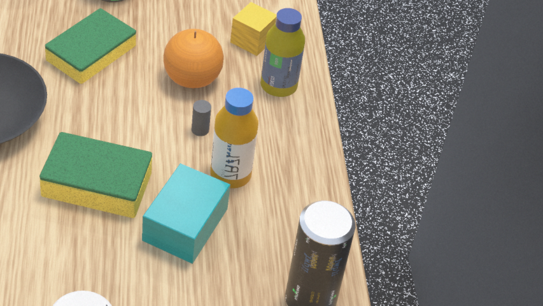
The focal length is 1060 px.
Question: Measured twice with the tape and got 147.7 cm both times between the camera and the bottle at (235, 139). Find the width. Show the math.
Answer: Depth ≈ 147.7 cm (as stated)
Edges: (213, 135), (256, 140)
Size in pixels = sqrt((256 - 213)^2 + (140 - 135)^2) = 43 px
Actual size = depth * size in pixels / focal length = 147.7 * 43 / 1060 = 6.0 cm
